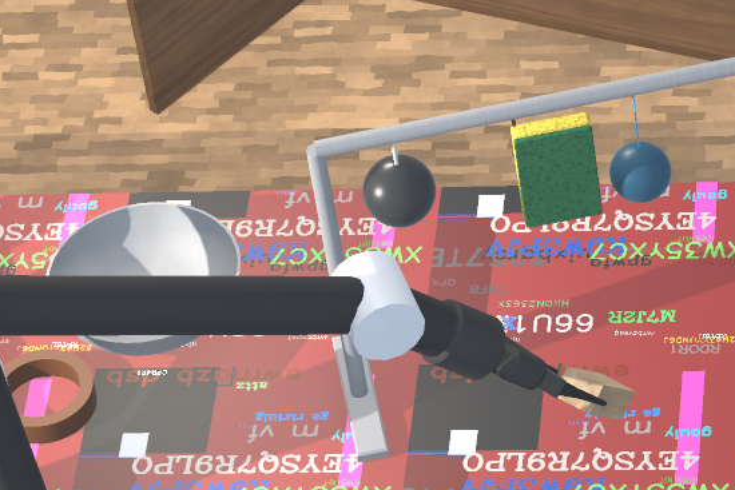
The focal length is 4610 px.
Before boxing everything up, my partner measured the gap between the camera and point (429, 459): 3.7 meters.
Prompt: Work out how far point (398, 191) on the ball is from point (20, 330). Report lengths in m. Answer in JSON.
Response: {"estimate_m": 0.4}

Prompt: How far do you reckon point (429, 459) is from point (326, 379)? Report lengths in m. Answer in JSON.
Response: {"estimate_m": 0.13}

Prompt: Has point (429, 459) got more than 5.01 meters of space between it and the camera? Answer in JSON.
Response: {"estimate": false}

